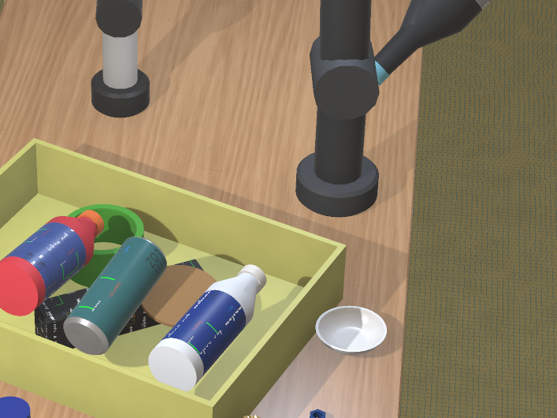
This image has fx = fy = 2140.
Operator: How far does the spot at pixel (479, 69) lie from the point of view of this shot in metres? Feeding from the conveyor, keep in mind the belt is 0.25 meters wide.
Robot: 4.43 meters
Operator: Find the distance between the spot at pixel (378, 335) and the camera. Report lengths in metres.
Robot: 2.3 meters
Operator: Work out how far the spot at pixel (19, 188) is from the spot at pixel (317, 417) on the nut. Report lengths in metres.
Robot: 0.48 meters
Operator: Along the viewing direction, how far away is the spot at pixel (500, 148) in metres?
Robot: 4.2 meters
